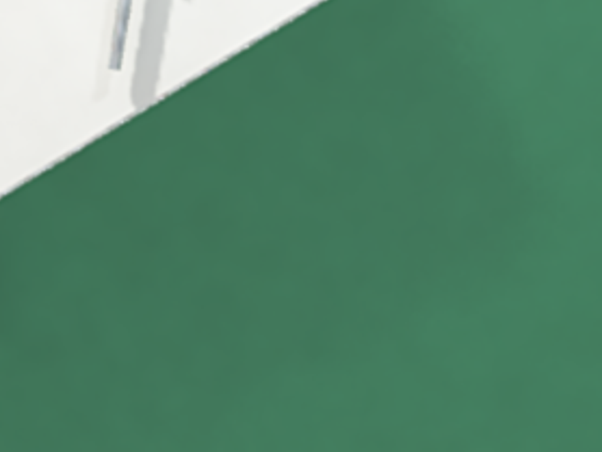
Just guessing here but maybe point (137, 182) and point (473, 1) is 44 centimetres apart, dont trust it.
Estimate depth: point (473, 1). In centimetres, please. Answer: 103.1 centimetres.
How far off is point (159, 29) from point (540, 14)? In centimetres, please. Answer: 80.7 centimetres.
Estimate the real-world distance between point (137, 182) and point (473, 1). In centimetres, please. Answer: 56.6 centimetres.
